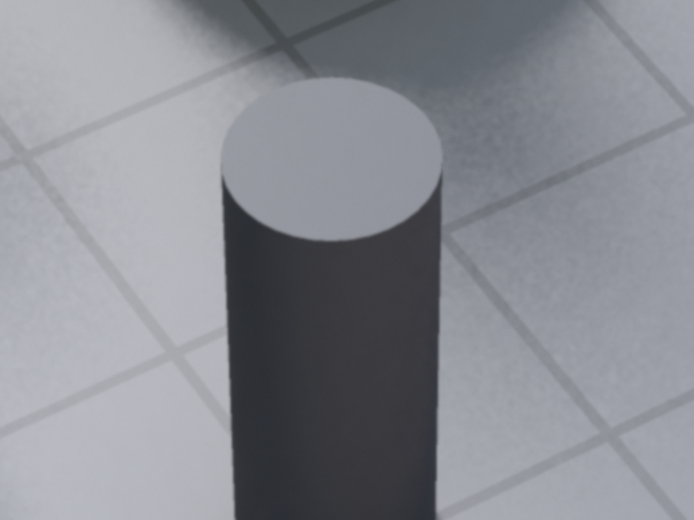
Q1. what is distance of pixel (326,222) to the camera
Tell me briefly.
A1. About 548 millimeters.

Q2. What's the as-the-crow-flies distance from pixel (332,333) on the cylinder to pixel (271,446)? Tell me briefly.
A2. Roughly 28 millimeters.

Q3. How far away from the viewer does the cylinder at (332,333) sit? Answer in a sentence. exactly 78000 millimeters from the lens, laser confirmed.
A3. It looks closer to 560 millimeters, so I'd double-check that 78000 millimeters.

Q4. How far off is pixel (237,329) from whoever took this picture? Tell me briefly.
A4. I'd say 571 millimeters.

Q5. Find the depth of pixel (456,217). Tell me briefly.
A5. Pixel (456,217) sits about 649 millimeters away.

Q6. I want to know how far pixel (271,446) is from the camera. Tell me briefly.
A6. I'd say 581 millimeters.

